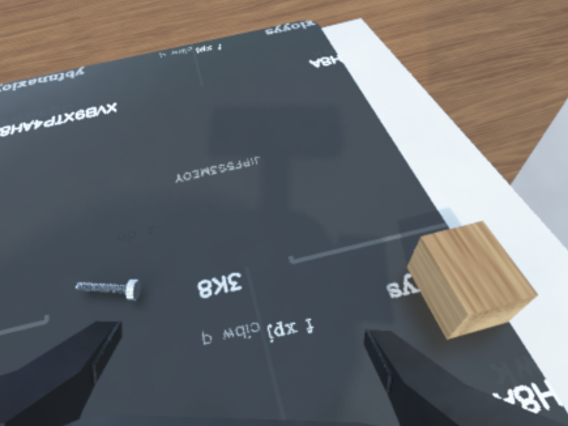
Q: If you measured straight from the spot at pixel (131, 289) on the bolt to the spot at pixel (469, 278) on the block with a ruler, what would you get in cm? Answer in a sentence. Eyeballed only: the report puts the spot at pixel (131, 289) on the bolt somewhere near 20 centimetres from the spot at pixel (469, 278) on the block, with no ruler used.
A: The vector from the spot at pixel (131, 289) on the bolt to the spot at pixel (469, 278) on the block has a length of 14.3 centimetres.
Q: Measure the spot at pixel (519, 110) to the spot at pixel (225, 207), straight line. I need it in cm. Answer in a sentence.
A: From the spot at pixel (519, 110) to the spot at pixel (225, 207) it is 158.6 centimetres.
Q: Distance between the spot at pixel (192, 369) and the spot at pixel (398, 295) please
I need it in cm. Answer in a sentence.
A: The distance from the spot at pixel (192, 369) to the spot at pixel (398, 295) is 9.7 centimetres.
